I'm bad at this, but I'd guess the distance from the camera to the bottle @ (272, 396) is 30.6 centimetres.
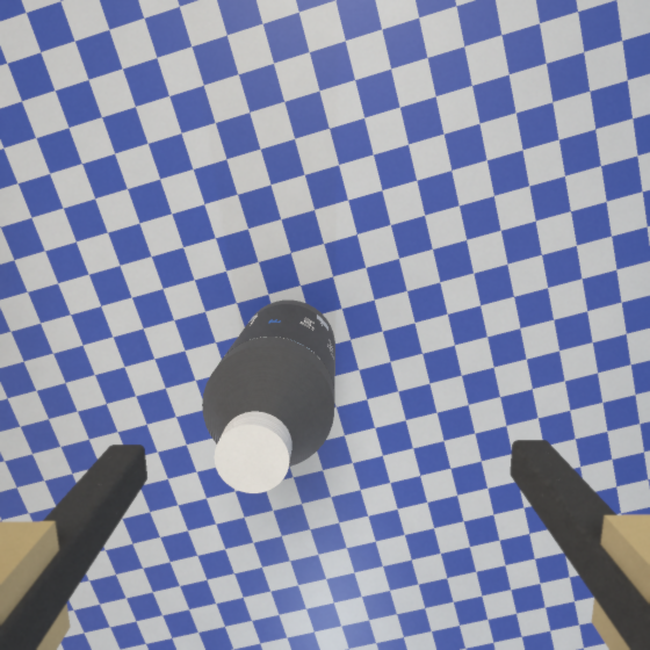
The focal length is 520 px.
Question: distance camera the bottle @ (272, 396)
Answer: 22.6 centimetres

